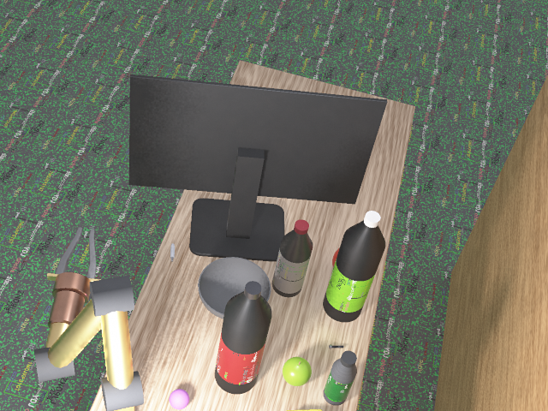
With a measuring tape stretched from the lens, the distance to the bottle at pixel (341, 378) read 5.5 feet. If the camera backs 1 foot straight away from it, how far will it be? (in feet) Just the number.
6.5
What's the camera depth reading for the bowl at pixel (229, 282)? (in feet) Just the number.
6.3
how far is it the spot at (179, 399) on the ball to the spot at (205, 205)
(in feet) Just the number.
1.7
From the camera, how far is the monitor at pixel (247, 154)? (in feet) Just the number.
5.9
